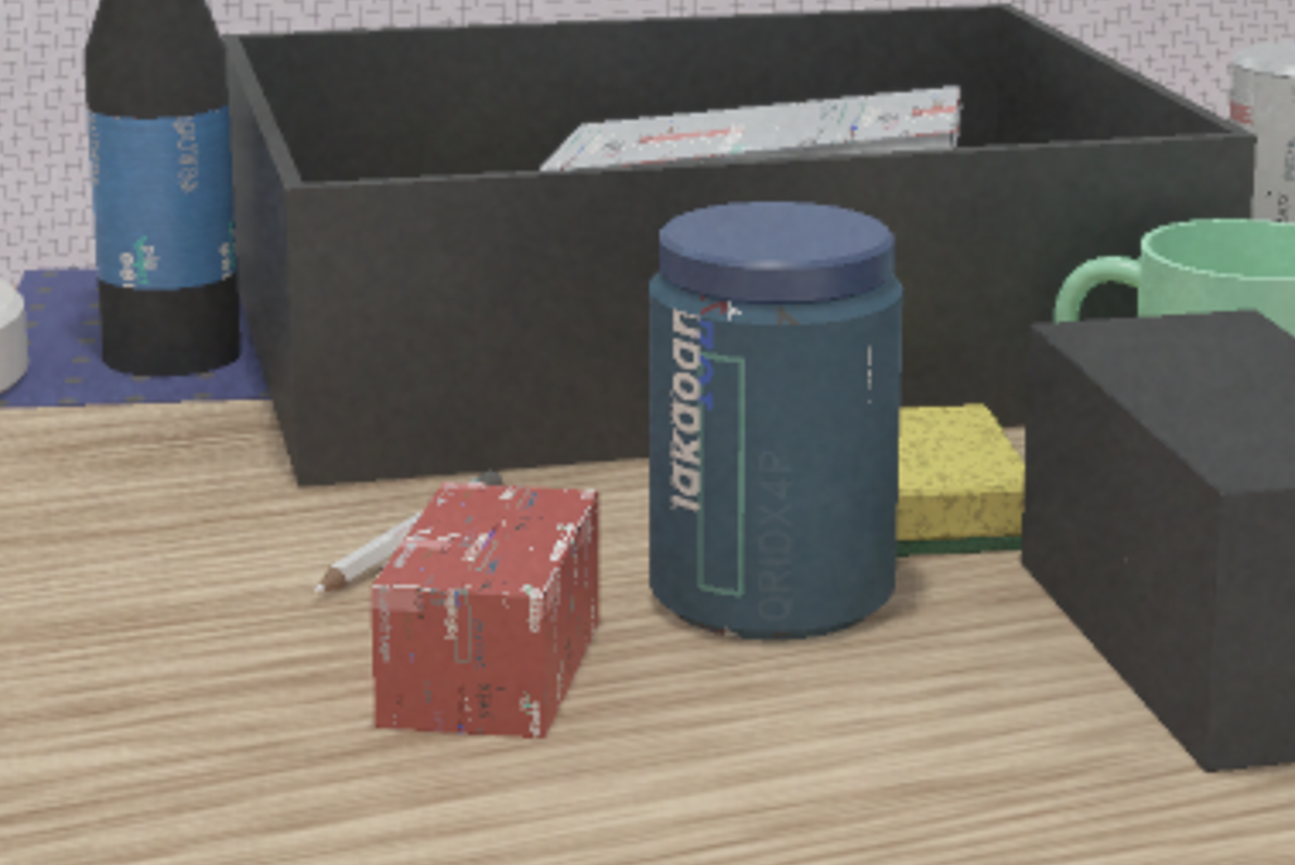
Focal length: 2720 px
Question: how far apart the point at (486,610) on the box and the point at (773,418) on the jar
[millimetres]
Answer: 119 millimetres

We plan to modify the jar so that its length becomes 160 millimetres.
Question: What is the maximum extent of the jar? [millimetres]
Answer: 150 millimetres

